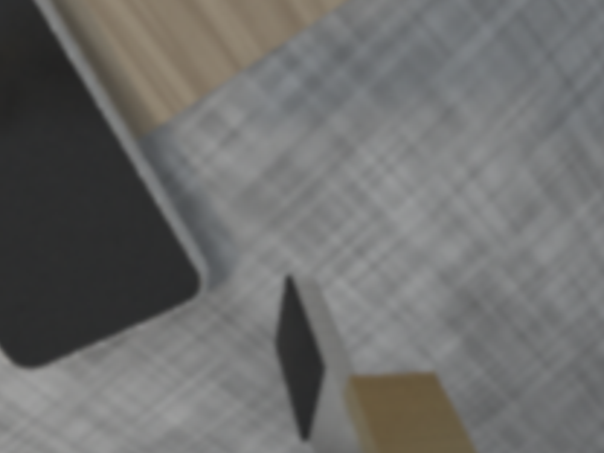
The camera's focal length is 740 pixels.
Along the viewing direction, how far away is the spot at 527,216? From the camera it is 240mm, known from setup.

240mm

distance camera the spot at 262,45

~194mm

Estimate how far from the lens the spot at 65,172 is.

~190mm

